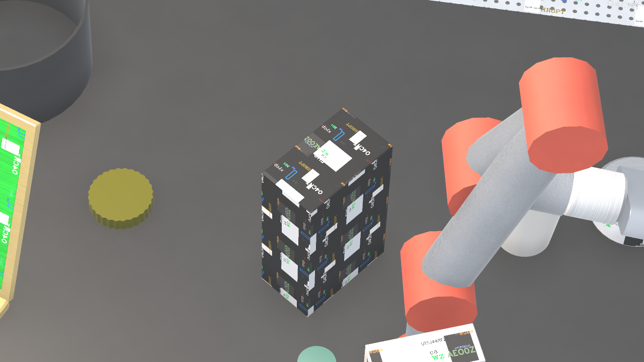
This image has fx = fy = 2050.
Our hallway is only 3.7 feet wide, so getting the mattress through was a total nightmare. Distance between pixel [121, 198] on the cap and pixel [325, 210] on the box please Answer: A straight line from pixel [121, 198] on the cap to pixel [325, 210] on the box would be 0.8 feet long.
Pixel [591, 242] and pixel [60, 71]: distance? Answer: Straight-line distance, pixel [591, 242] to pixel [60, 71]: 1.7 feet.
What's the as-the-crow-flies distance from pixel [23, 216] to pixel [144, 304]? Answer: Taking depth into account, pixel [23, 216] and pixel [144, 304] are 0.5 feet apart.
